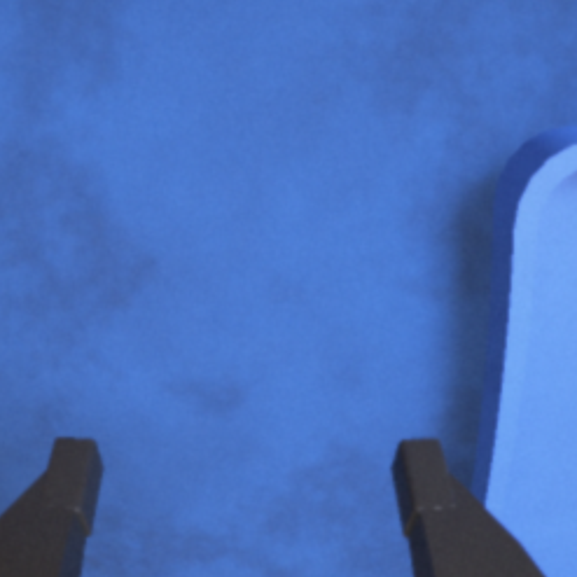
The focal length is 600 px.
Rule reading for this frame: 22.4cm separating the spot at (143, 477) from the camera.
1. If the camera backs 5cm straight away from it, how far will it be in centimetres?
27.4cm
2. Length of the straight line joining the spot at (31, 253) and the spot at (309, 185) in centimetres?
roughly 9.2cm
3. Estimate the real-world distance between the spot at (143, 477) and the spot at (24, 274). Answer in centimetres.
roughly 9.4cm
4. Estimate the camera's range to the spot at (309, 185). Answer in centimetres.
roughly 17.3cm
